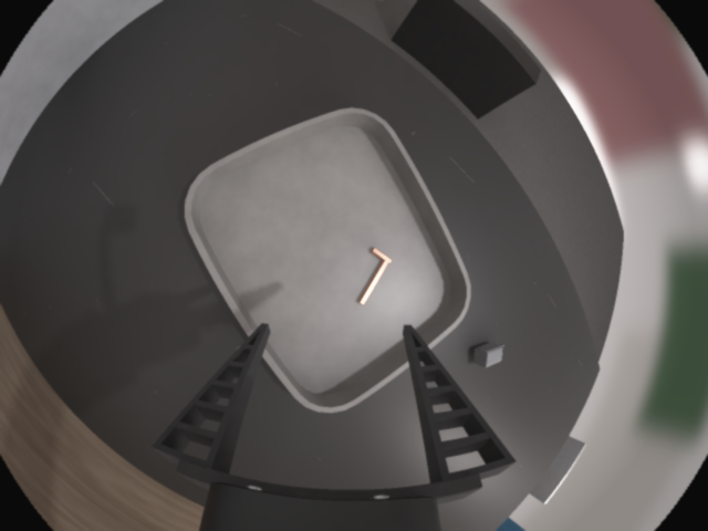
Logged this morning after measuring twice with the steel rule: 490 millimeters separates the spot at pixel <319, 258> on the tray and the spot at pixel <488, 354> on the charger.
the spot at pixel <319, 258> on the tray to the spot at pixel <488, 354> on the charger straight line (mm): 490
